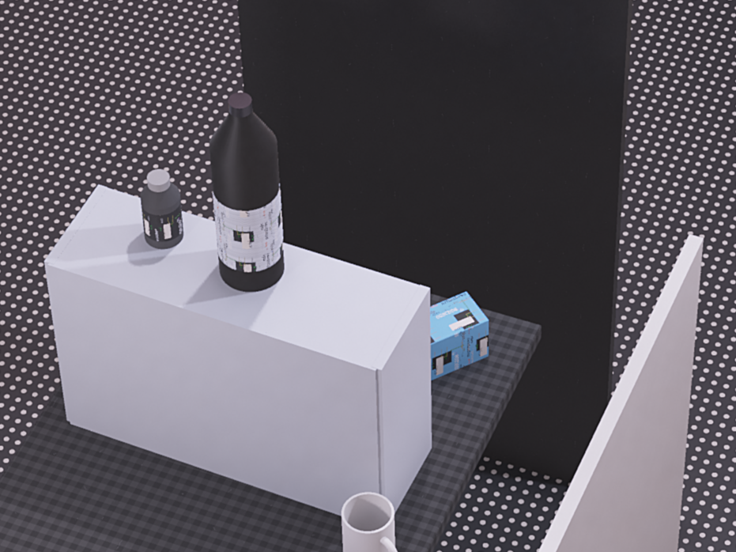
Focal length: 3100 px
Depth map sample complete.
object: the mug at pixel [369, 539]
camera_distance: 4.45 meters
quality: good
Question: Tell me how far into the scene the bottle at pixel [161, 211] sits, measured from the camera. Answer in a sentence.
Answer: The depth is 4.45 meters.

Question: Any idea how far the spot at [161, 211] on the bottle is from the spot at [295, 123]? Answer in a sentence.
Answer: I get 0.87 meters.

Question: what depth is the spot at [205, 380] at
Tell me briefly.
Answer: 4.53 meters from the camera.

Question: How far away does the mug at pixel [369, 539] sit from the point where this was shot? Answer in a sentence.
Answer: No need to estimate: it's 4.45 meters.

